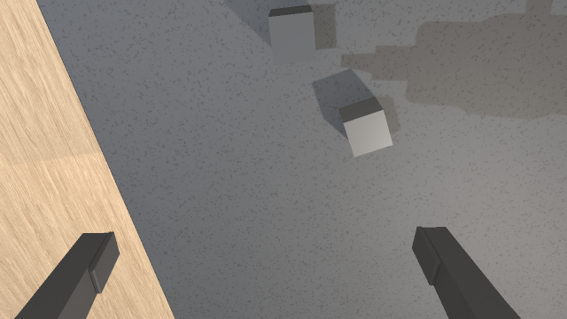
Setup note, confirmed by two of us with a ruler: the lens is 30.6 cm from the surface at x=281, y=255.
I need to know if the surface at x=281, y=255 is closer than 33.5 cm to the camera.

Yes

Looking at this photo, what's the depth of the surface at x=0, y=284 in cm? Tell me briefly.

130 cm from the camera.

